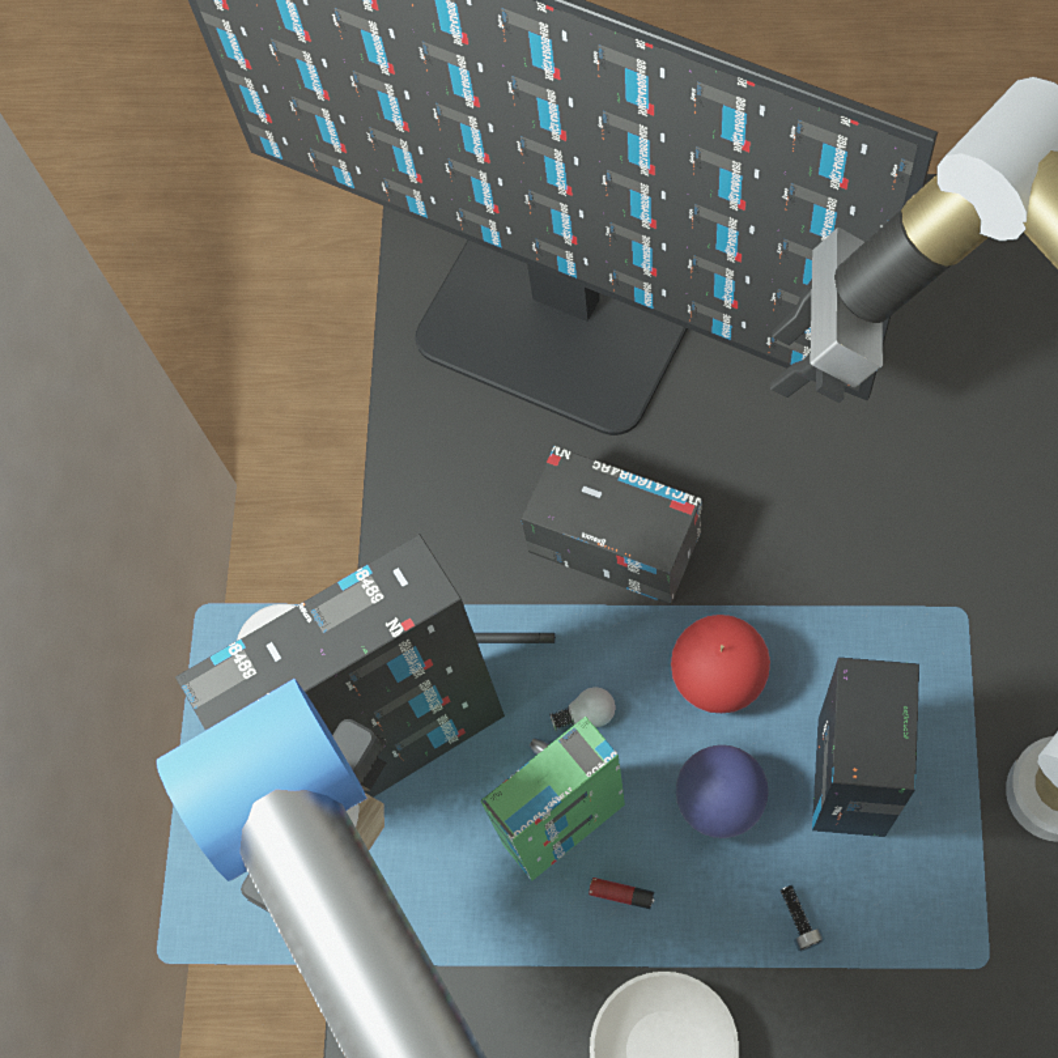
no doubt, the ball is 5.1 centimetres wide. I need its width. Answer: 5.1 centimetres.
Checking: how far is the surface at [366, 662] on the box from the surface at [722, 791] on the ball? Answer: ~23.1 centimetres.
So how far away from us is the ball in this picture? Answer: ~89.5 centimetres.
